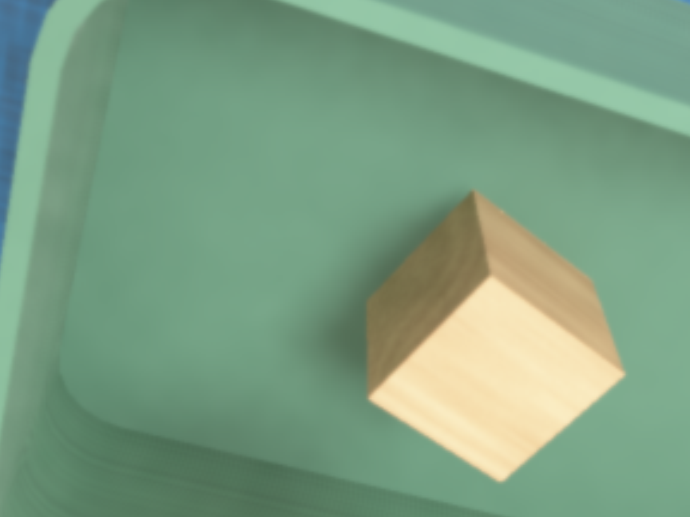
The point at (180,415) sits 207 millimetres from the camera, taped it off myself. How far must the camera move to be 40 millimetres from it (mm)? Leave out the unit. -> 167
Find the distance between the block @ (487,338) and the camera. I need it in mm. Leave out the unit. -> 162
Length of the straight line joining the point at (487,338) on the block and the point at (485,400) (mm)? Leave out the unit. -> 12
